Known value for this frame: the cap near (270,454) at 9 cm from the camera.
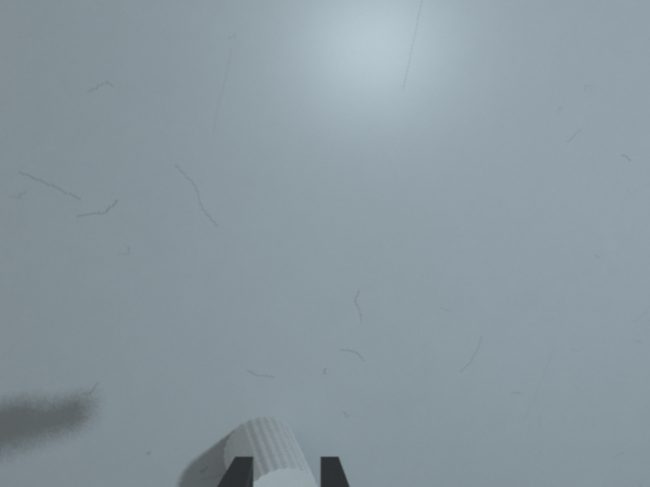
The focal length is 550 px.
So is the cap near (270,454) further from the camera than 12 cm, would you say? no
